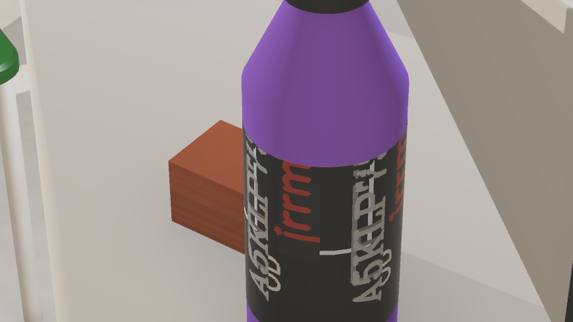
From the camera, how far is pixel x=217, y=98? 746 mm
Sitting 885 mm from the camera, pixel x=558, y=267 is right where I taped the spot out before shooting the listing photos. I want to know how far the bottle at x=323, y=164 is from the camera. 544 mm
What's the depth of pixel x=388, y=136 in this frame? 549 mm
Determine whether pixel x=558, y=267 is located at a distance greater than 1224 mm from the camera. No
